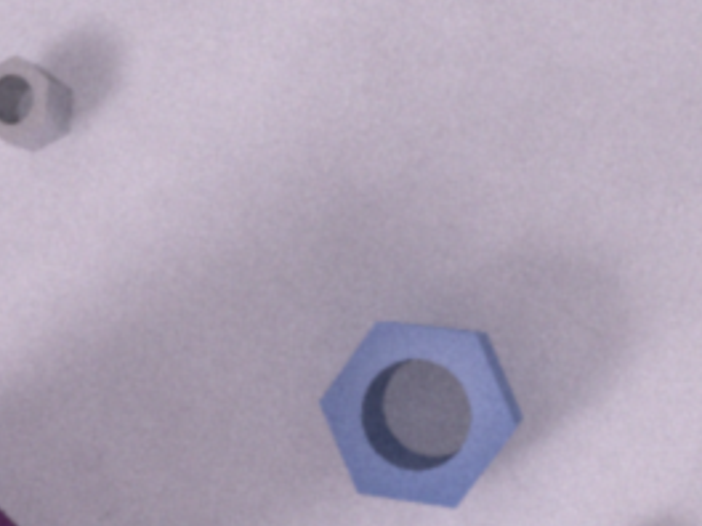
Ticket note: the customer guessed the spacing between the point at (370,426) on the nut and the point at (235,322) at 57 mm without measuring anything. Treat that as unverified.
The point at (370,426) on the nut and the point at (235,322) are 48 mm apart.
